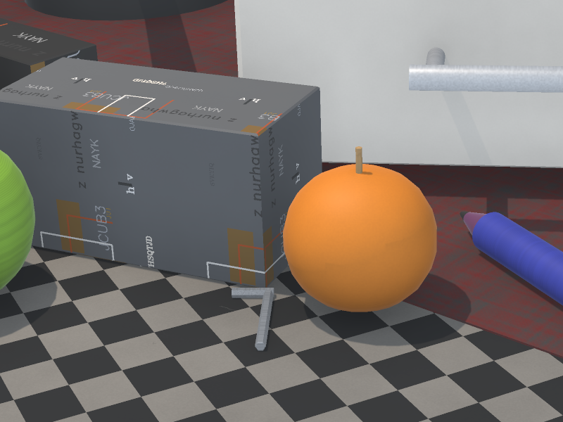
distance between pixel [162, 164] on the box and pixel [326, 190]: 3 inches
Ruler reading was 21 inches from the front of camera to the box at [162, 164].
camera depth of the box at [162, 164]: 21 inches
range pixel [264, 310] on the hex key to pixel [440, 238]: 4 inches
